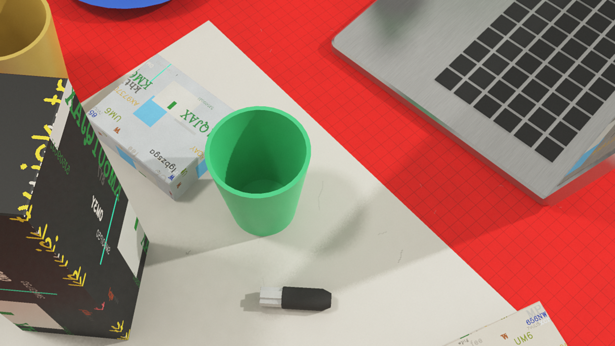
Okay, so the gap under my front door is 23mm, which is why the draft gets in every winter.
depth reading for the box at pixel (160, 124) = 506mm.
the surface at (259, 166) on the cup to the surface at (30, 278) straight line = 188mm.
